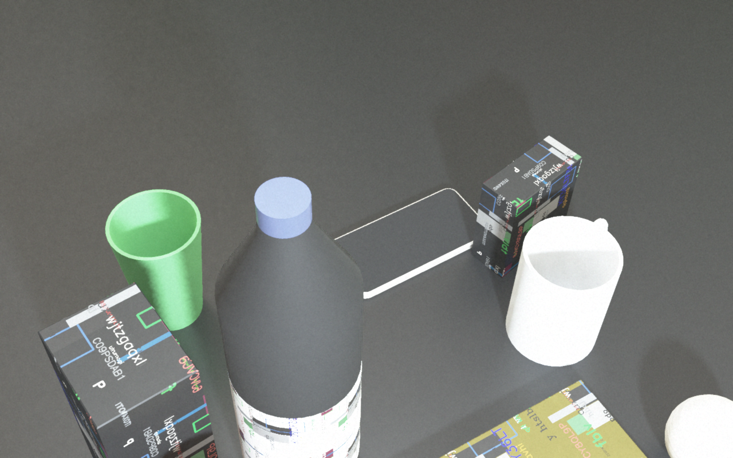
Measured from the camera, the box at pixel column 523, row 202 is 78 cm away.
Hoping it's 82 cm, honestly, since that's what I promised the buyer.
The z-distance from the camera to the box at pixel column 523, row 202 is 78 cm.
